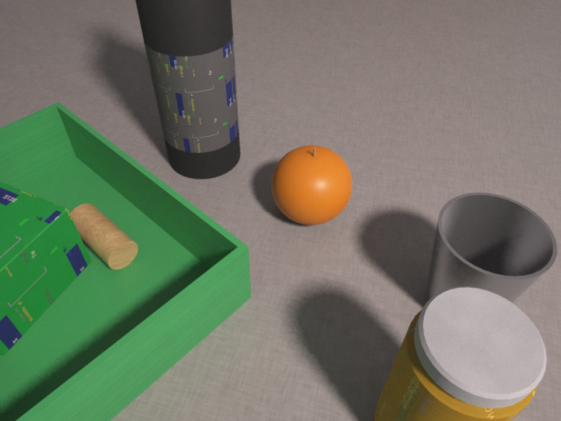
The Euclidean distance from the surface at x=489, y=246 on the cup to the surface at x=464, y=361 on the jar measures 20 centimetres.
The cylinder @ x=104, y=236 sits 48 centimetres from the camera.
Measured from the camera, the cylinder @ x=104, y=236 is 48 centimetres away.
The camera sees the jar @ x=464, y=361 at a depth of 27 centimetres.
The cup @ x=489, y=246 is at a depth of 46 centimetres.
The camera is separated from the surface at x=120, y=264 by 49 centimetres.
